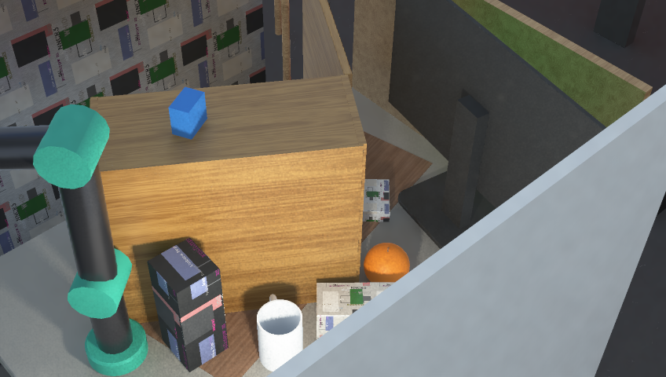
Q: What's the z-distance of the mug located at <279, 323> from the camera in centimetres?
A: 152
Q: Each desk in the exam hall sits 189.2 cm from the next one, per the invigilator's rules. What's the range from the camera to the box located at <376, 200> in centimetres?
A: 174
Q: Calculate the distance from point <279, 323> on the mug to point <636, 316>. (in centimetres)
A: 158
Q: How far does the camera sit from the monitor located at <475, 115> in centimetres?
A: 153
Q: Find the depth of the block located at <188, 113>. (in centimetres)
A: 133
